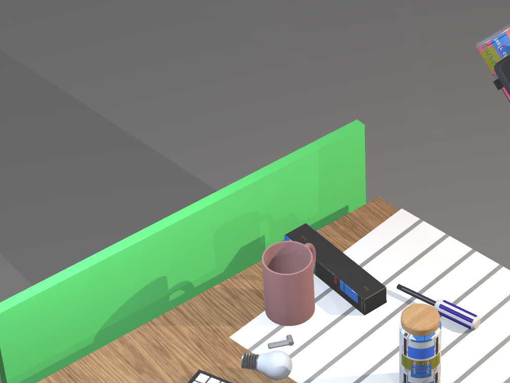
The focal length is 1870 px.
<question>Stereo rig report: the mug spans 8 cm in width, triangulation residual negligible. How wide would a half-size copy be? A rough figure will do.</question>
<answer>4 cm</answer>
